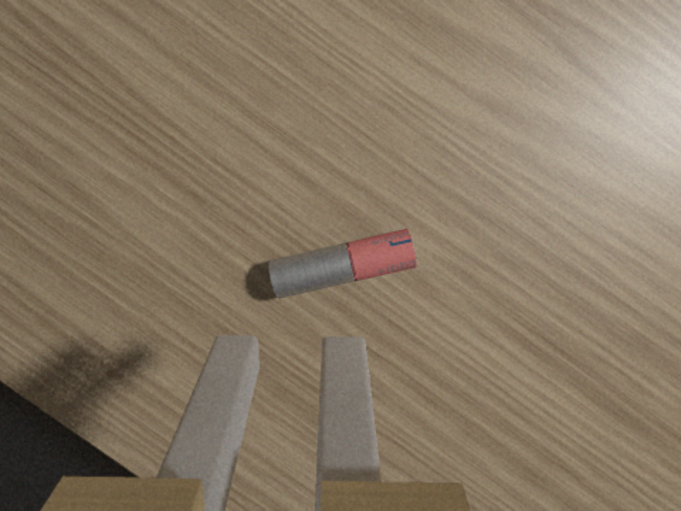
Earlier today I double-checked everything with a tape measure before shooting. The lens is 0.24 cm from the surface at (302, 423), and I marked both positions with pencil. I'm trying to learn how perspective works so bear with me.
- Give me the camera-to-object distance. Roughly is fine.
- Roughly 0.24 m. The 0.24 cm figure must have the wrong number or unit.
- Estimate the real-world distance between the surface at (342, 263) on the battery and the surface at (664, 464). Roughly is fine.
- 0.19 m or so.
